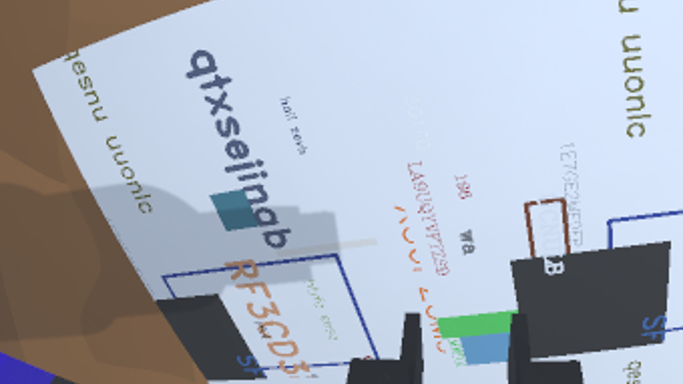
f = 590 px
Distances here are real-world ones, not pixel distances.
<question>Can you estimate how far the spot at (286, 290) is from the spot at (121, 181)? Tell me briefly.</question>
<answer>That's roughly 8 cm.</answer>
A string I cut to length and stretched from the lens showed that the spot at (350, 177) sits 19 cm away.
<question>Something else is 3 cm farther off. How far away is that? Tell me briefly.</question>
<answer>That would be 22 cm.</answer>
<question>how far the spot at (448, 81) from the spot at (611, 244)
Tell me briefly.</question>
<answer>Straight line: 8 cm.</answer>
